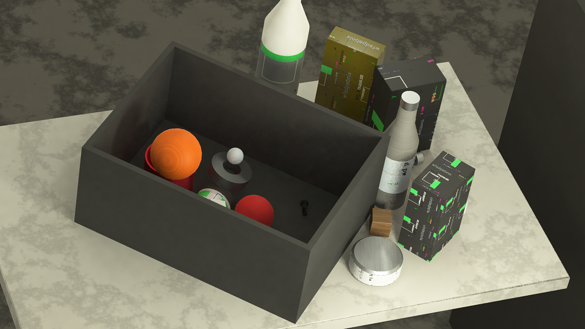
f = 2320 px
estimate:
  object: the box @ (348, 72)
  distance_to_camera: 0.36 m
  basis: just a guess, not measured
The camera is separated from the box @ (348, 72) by 3.9 m.
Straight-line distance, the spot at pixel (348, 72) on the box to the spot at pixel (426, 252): 0.35 m.
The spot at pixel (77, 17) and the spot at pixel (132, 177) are 1.67 m apart.
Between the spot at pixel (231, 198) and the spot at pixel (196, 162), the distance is 0.12 m.
